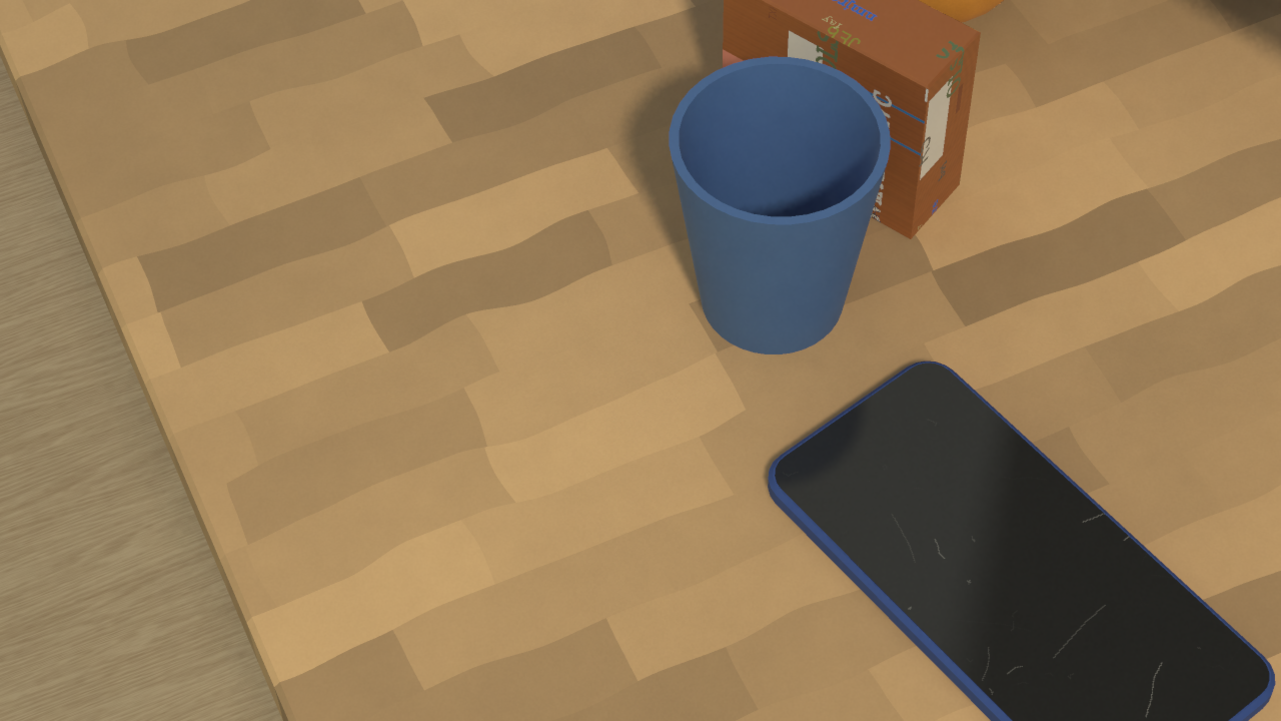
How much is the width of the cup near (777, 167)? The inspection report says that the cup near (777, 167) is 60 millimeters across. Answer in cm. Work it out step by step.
Physical size ≈ 6.0 cm (from the question)
There's nothing to calculate: the width is 6.0 cm.
